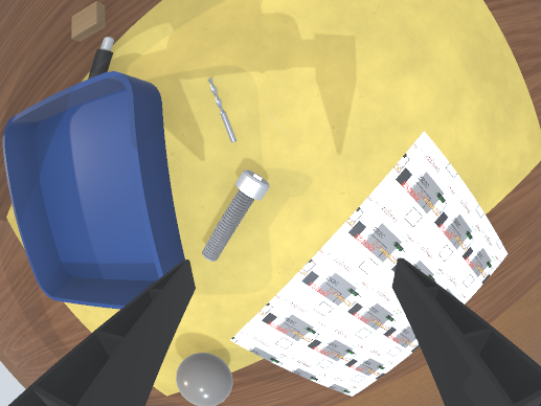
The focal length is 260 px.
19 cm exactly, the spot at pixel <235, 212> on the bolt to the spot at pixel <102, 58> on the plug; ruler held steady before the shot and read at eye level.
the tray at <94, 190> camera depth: 22.2 cm.
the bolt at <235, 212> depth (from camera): 20.6 cm.
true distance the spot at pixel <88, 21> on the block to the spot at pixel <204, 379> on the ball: 37.7 cm.
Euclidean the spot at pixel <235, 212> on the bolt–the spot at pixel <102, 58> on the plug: 19 cm.
